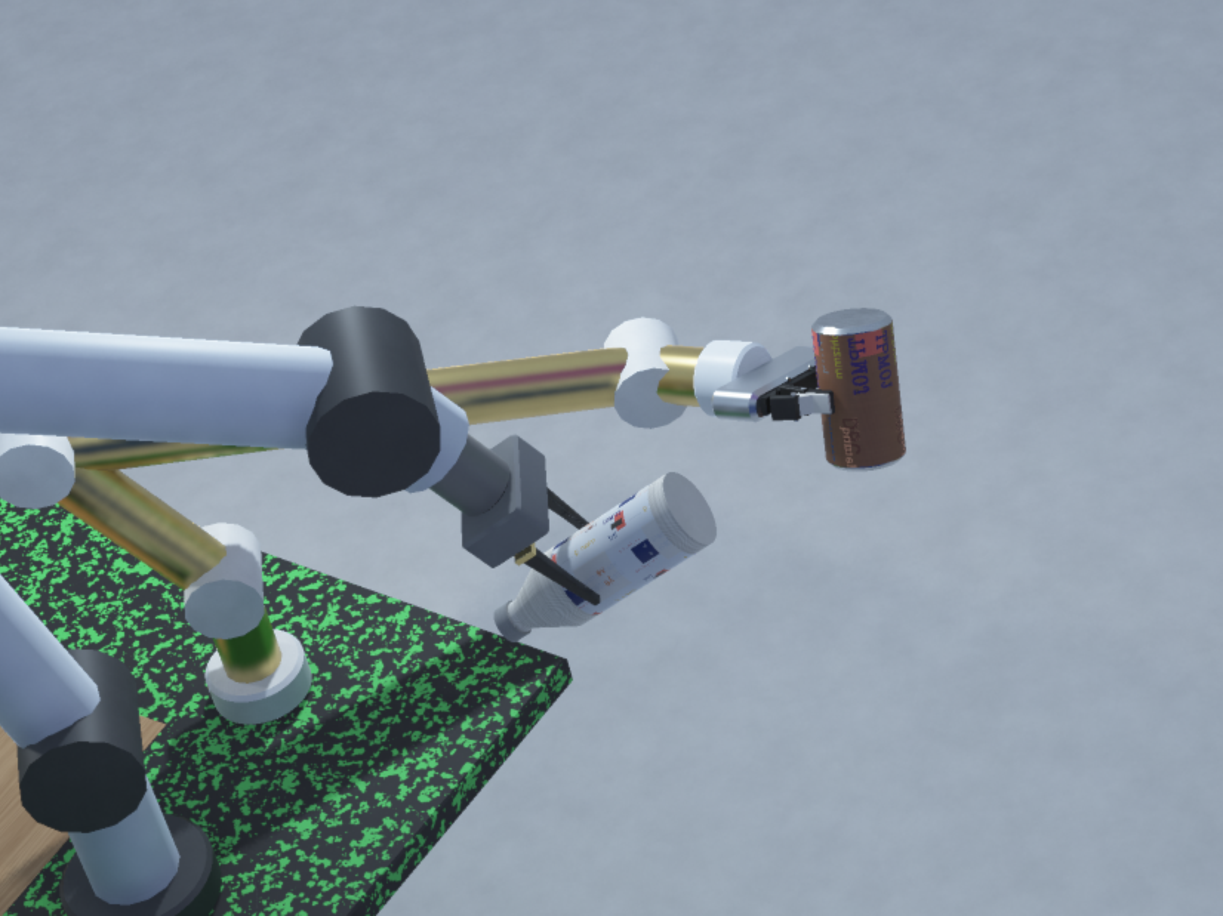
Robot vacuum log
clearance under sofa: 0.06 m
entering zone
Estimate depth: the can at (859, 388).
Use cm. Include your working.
True size ≈ 13.0 cm
Endpoints: (850, 310), (868, 469)
Apparent size = √((868 − 850)² + (469 − 310)²) = 160 px
Focal length ≈ 3060 px
Distance from the camera = focal length × true size / apparent size = 3060 × 13.0 / 160 = 248.6 cm
